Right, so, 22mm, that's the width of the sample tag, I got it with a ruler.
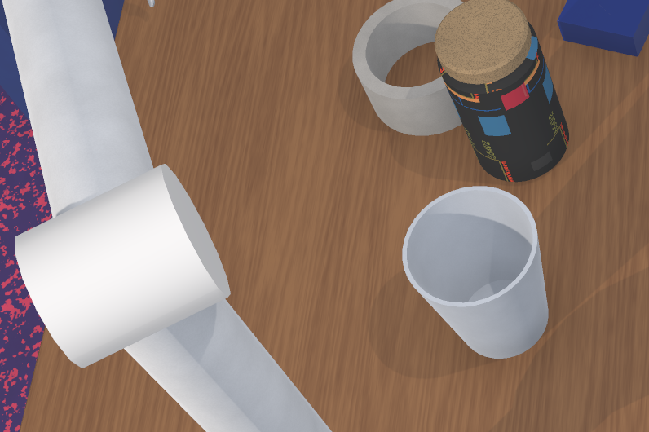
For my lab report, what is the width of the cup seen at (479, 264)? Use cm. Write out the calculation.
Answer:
Depth ≈ 111.8 cm
Edge pixels: (430, 203), (545, 327)
Size in pixels = sqrt((545 - 430)^2 + (327 - 203)^2) = 169 px
Focal length ≈ 1700 px
Real size = depth * size in pixels / focal length = 111.8 * 169 / 1700 = 11.1 cm
